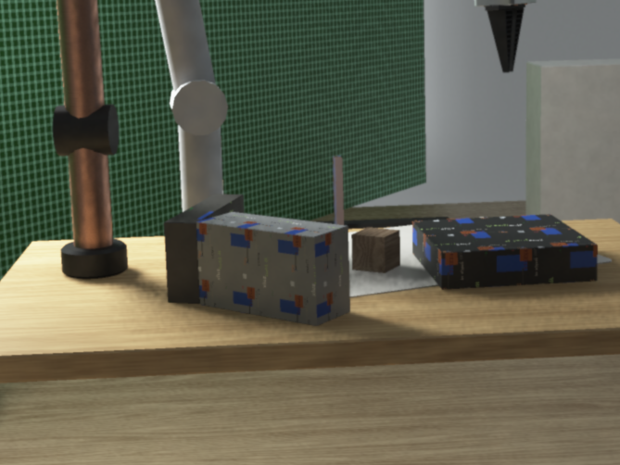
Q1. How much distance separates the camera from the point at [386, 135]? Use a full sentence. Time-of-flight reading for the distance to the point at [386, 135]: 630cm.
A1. The z-distance from the camera to the point at [386, 135] is 630cm.

